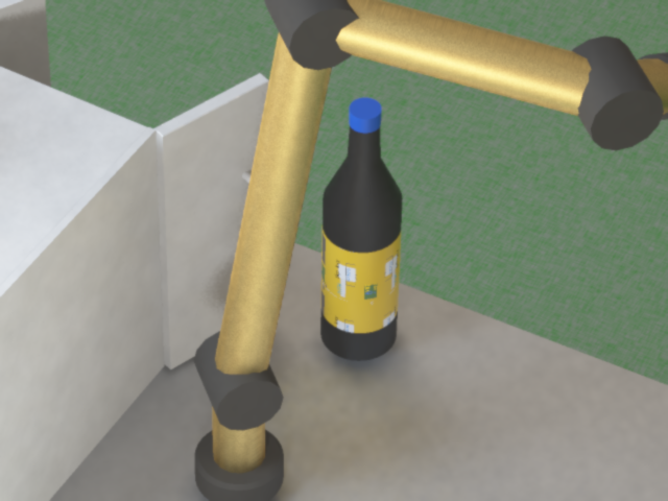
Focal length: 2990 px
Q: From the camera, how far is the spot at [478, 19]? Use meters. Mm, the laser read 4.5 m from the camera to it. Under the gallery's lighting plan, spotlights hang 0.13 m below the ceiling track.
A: 4.5 m
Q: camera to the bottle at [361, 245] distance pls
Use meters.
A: 2.9 m
